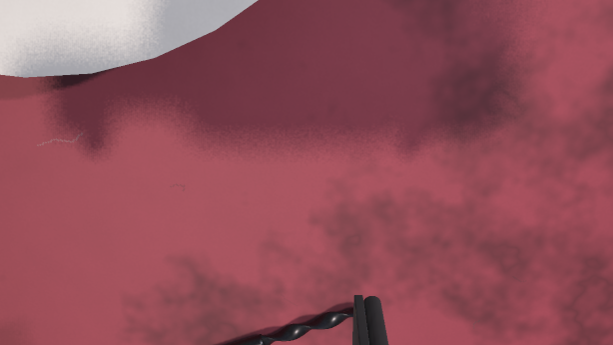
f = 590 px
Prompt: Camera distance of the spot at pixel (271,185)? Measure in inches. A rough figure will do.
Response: 7

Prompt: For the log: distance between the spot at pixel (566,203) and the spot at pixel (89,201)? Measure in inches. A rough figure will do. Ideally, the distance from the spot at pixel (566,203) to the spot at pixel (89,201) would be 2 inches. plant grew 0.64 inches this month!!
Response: 6

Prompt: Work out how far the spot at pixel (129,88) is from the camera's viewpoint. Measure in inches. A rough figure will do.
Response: 7

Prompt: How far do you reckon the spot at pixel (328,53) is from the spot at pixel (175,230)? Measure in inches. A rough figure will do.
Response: 3

